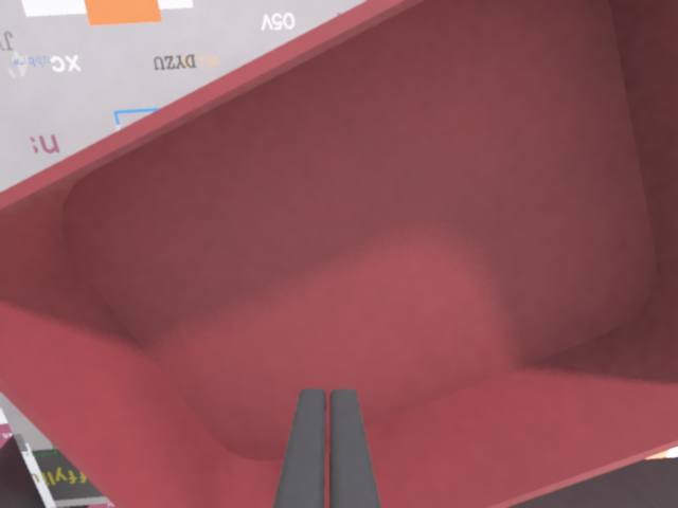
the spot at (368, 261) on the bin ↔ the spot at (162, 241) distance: 0.117 m
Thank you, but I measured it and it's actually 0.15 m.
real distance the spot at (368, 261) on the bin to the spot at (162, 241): 0.15 m
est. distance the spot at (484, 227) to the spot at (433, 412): 0.165 m
